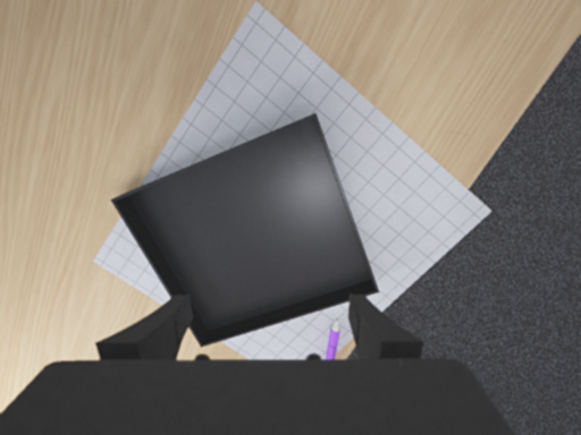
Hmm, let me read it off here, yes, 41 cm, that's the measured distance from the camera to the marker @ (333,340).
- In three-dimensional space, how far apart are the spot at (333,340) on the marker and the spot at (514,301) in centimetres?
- I get 118.1 centimetres.
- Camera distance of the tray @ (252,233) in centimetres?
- That's 37.3 centimetres.
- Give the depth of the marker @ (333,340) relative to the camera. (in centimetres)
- According to the information above, 41 centimetres.
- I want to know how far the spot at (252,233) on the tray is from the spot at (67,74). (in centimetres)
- It comes to 26.4 centimetres.
